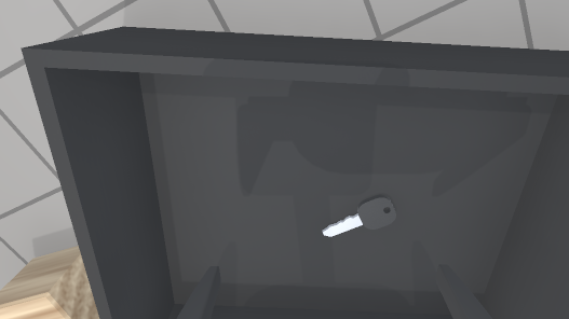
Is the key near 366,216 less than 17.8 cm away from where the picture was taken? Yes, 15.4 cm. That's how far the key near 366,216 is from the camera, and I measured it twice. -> yes
